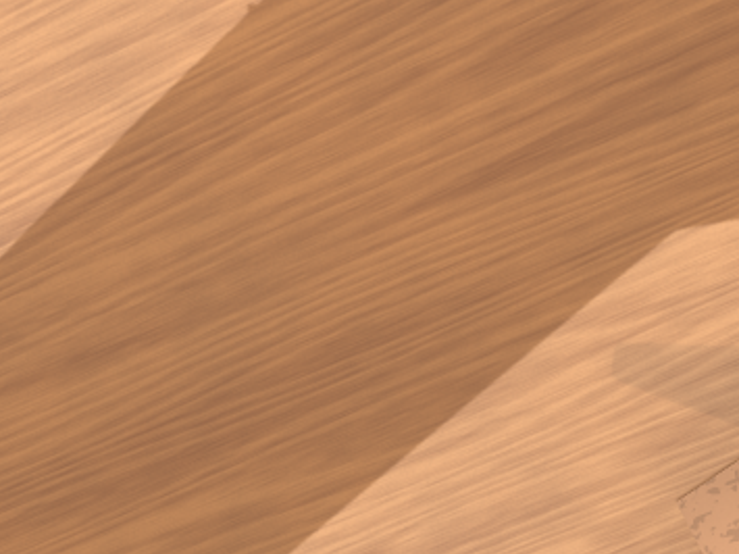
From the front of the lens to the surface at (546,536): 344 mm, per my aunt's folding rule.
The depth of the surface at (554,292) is 311 mm.
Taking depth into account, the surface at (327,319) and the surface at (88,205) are 75 mm apart.
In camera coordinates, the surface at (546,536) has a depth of 344 mm.
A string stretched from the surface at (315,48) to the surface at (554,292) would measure 98 mm.
